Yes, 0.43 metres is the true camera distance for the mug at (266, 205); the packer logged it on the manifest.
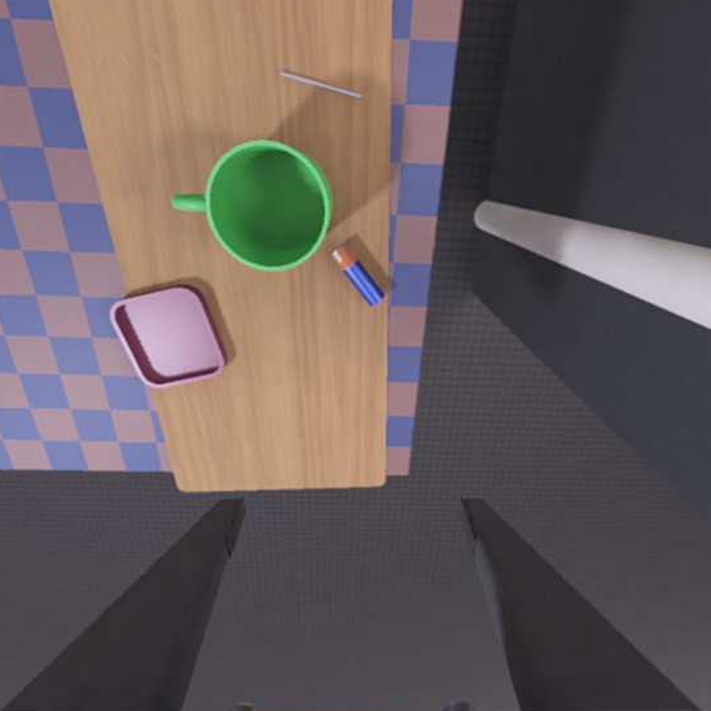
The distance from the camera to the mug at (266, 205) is 0.43 metres.
